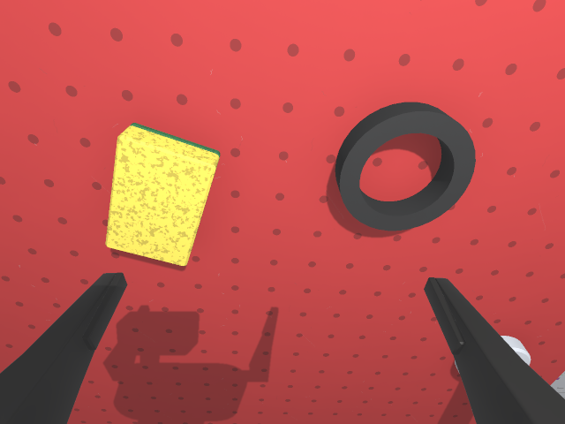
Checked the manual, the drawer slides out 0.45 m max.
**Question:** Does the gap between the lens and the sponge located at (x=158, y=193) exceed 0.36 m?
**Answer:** No.

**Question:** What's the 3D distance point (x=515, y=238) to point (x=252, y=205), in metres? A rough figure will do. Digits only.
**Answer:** 0.27

